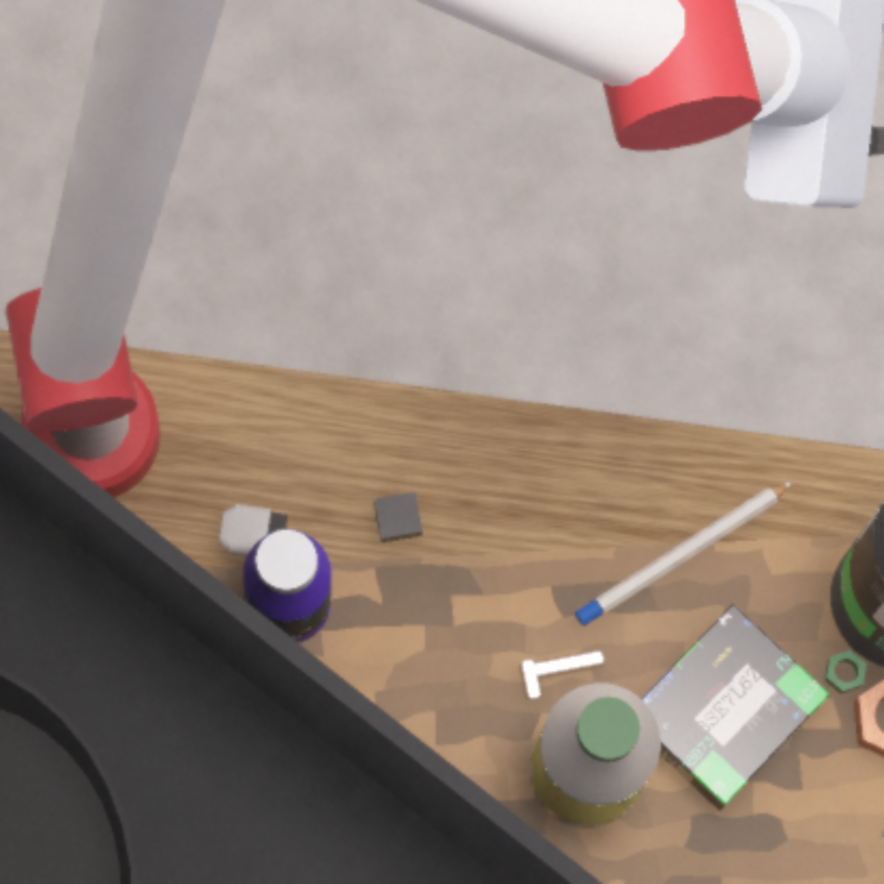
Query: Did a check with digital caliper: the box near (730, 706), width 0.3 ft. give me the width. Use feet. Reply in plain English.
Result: 0.3 ft
